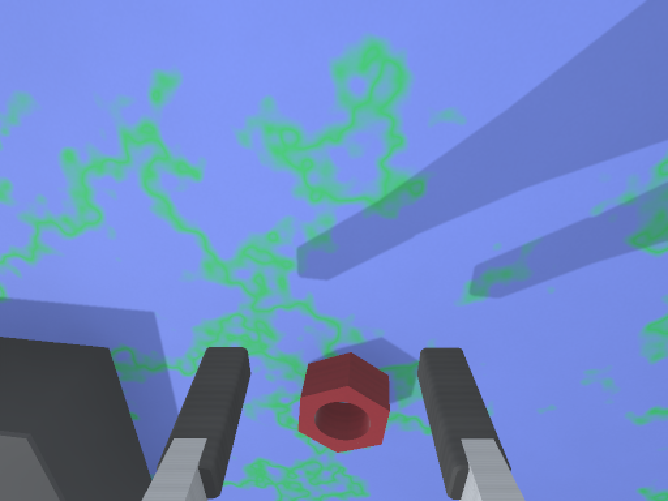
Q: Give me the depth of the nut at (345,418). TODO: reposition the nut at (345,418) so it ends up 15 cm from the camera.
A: 12.2 cm
